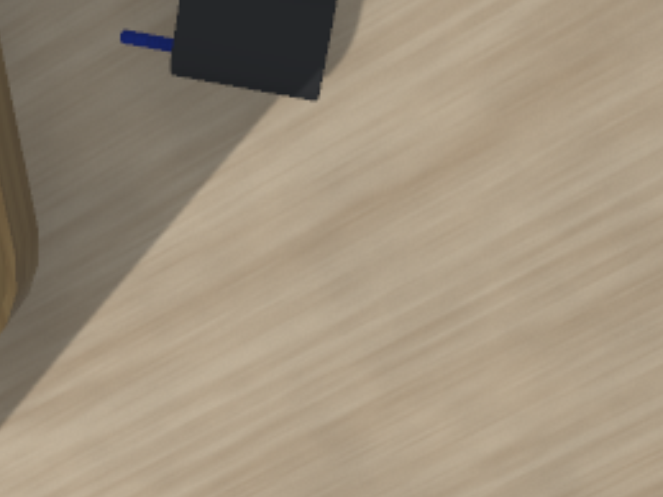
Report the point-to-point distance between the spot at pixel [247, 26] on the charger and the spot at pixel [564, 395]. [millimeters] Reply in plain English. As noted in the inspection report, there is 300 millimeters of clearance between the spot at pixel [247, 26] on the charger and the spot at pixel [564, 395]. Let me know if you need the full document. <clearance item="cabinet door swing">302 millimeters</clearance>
Going straight from the spot at pixel [247, 26] on the charger to the spot at pixel [564, 395] covers 300 millimeters.
